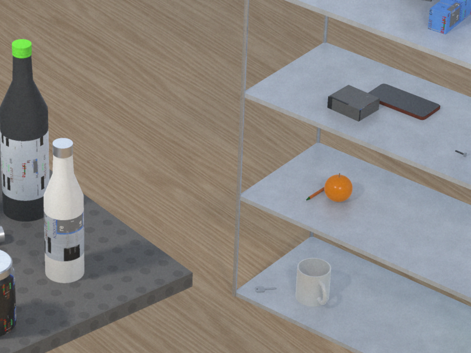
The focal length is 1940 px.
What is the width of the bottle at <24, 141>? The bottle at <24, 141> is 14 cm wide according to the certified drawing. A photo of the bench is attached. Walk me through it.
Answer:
True size ≈ 14.0 cm (from the question)
No estimate is needed, so the answer is 14.0 cm.
